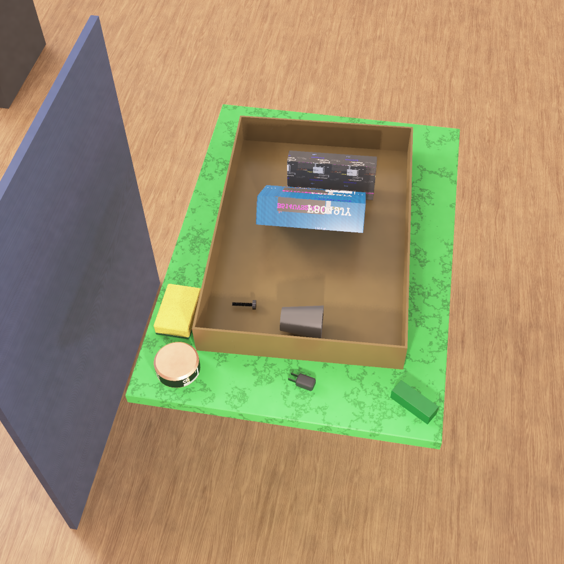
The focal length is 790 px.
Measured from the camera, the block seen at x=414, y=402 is 4.7 feet away.
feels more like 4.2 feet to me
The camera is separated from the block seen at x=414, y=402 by 4.7 feet.
